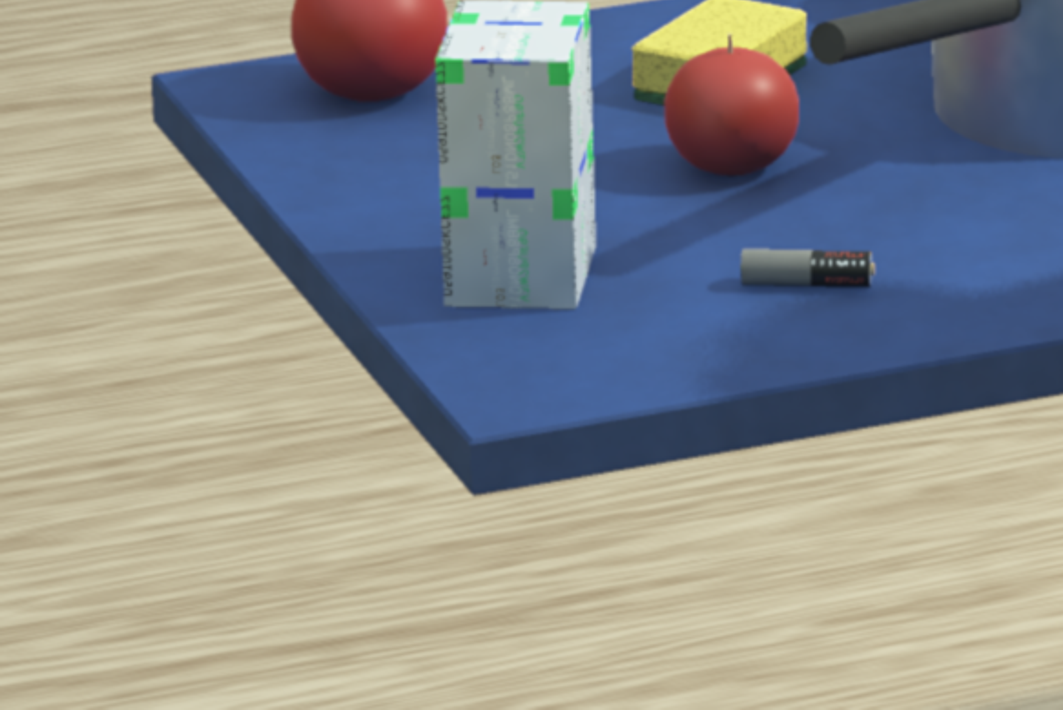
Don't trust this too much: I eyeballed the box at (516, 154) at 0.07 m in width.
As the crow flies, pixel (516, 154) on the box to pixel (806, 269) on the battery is 0.16 m.
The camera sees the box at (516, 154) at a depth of 3.86 m.
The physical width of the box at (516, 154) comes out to 0.08 m.
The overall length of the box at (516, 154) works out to 0.15 m.
